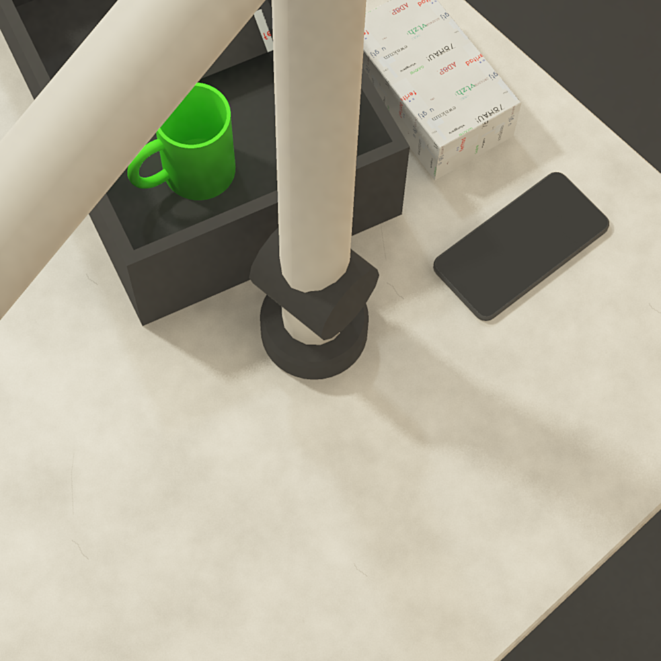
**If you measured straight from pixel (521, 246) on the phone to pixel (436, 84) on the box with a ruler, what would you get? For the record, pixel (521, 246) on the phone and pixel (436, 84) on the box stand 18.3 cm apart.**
18.3 cm.

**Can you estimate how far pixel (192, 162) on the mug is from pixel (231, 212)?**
10.8 cm.

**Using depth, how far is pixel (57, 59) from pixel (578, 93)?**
142 cm.

